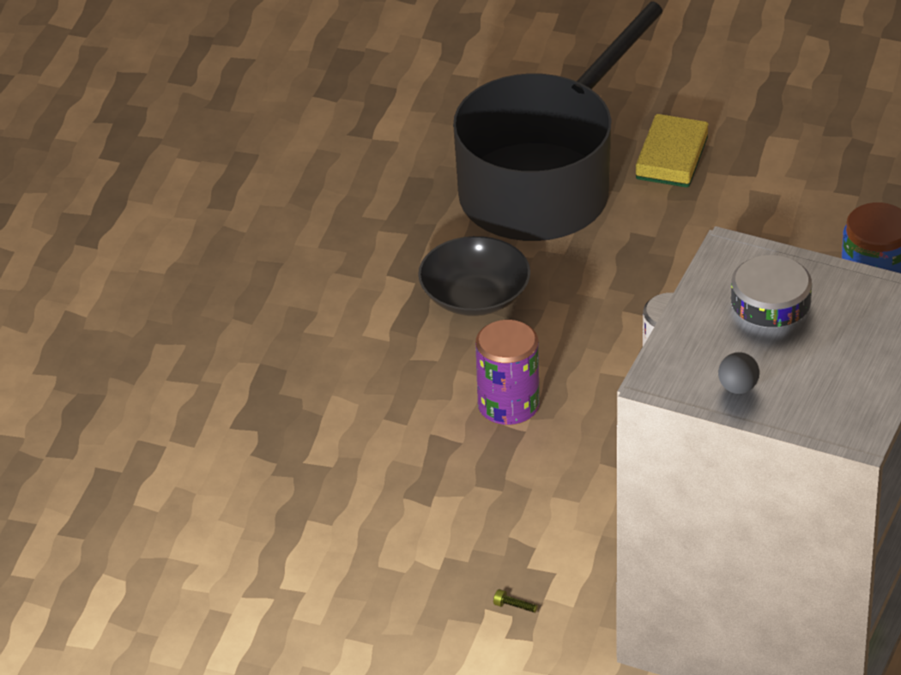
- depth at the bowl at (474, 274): 4.25 m
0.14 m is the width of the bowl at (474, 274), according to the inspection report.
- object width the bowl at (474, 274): 0.14 m
